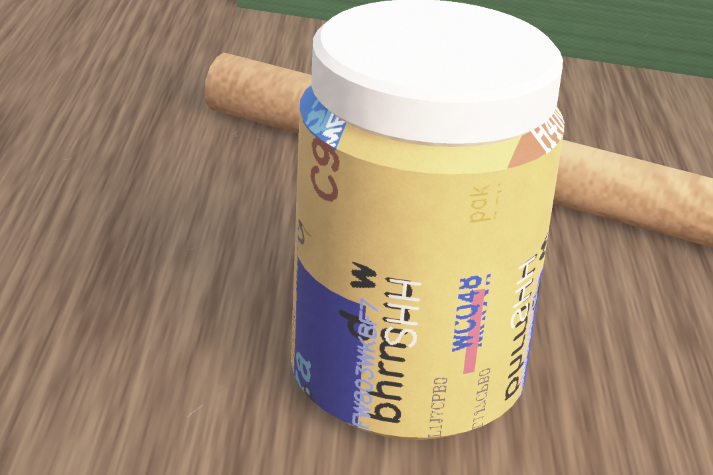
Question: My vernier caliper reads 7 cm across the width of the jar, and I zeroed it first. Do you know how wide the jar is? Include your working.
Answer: Actual size = 7.0 cm (given)
So the width is 7.0 cm.
